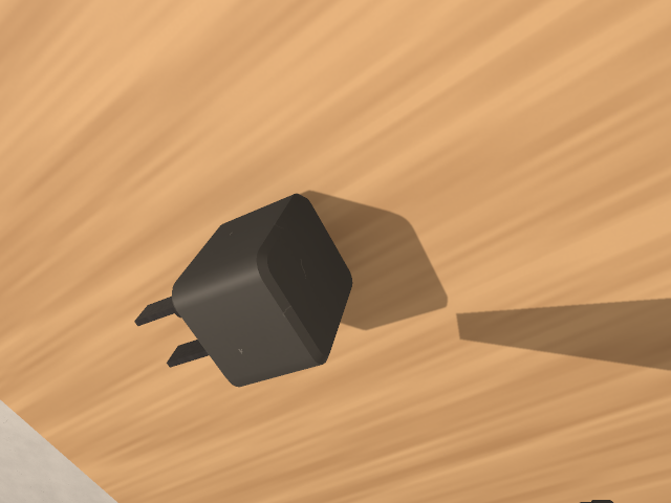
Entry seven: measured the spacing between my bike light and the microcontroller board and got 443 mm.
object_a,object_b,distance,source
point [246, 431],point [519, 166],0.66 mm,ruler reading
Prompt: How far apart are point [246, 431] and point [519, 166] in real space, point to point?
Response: 0.66 mm can't be right. It looks like about 115 mm.

